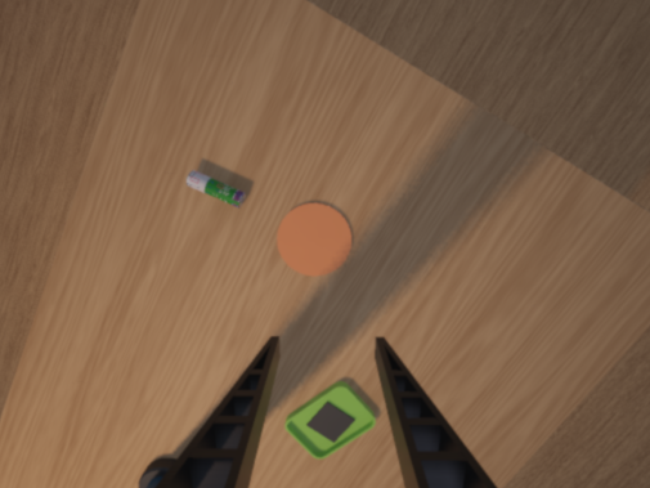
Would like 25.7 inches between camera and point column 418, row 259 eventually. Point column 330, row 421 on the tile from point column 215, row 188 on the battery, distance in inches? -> 15.2 inches
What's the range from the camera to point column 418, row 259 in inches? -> 16.1 inches
